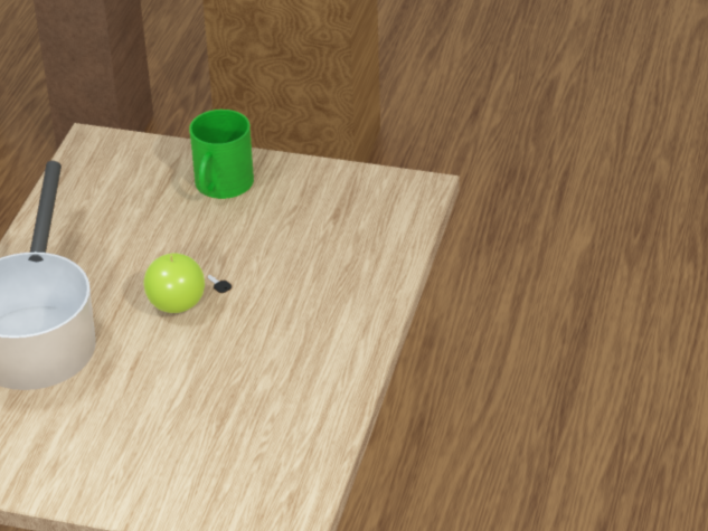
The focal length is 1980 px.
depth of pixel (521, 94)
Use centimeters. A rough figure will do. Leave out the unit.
462
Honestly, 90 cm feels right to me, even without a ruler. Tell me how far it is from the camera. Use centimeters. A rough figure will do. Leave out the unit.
462
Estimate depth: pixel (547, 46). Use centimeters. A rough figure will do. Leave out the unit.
477
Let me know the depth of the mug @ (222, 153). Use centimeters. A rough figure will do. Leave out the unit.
283
